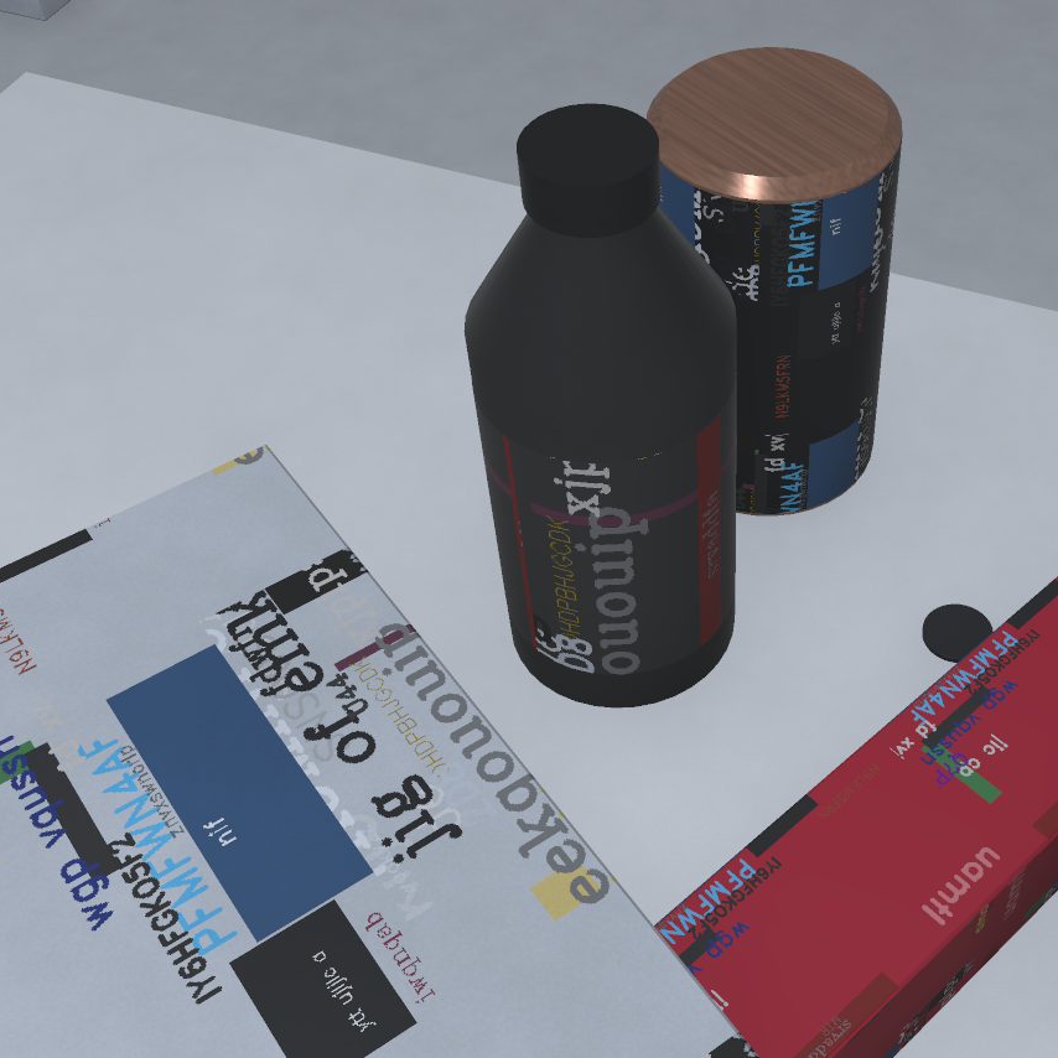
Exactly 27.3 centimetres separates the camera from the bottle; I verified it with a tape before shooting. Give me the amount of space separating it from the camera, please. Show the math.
Distance from the camera = 27.3 cm (as stated)
There's nothing to calculate: the depth is 27.3 cm.
